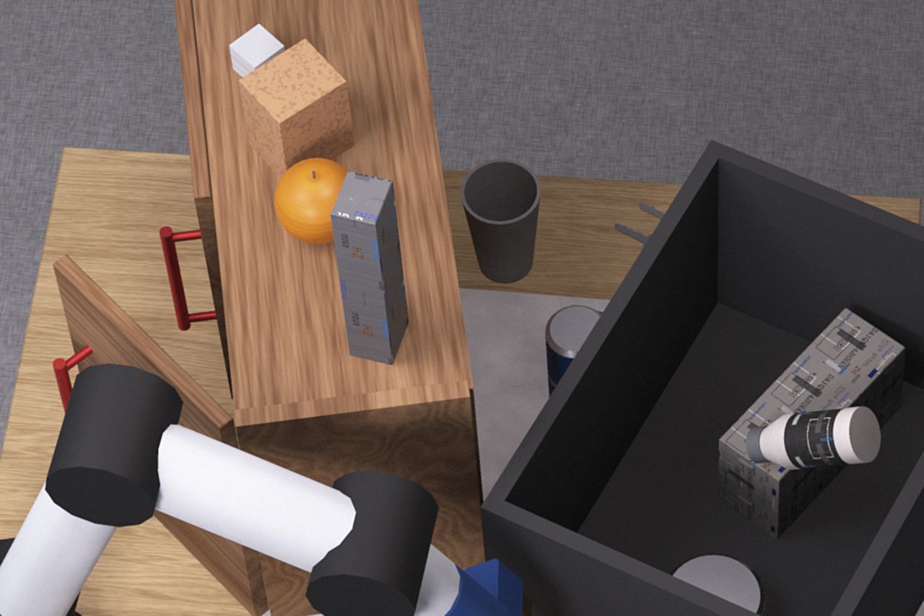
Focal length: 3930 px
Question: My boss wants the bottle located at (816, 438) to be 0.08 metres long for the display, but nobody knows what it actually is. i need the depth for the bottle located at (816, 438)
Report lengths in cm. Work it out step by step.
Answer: Physical size ≈ 11.4 cm
Opposite edges: (746, 445), (879, 433)
Size in pixels = sqrt((879 - 746)^2 + (445 - 433)^2) = 134 px
Depth = focal length * physical size / size in pixels = 3930 * 11.4 / 134 = 334.3 cm
